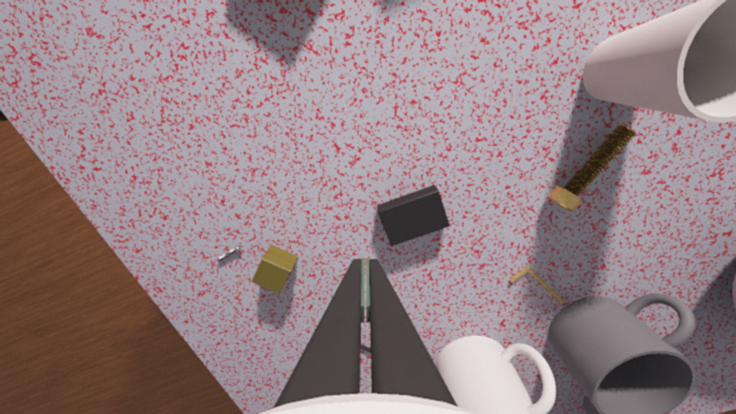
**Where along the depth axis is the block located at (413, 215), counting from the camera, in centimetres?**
28cm.

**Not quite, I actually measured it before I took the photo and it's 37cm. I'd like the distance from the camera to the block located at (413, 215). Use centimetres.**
37cm.

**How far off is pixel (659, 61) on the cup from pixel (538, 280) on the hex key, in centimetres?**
29cm.

